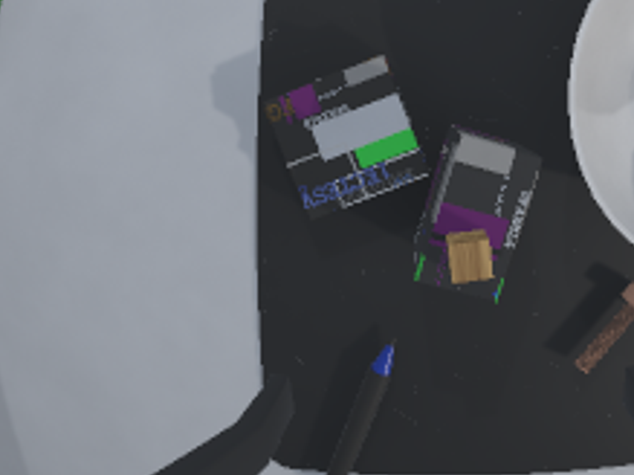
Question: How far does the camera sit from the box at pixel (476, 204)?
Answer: Approximately 26.3 centimetres.

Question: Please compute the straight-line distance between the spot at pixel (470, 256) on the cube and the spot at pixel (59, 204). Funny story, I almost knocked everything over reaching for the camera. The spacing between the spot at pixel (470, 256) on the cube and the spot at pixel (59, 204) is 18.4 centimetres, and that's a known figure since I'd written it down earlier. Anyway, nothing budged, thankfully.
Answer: 18.4 centimetres.

